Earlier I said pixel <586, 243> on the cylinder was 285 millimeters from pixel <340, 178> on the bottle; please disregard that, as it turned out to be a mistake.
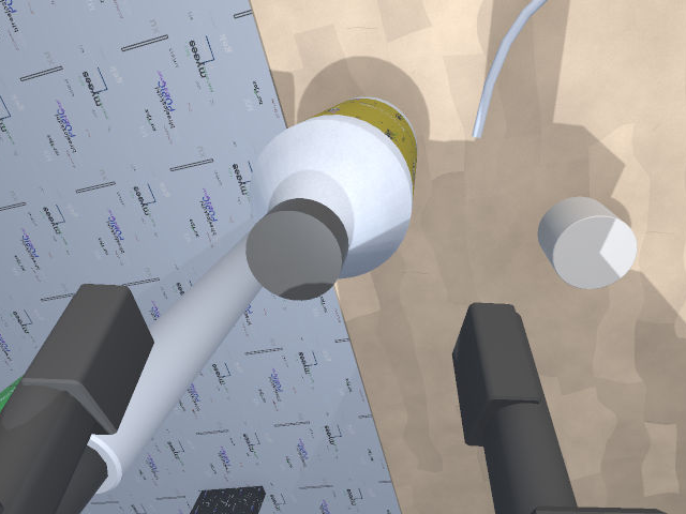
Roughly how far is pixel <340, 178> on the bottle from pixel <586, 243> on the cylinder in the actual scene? 180 millimeters
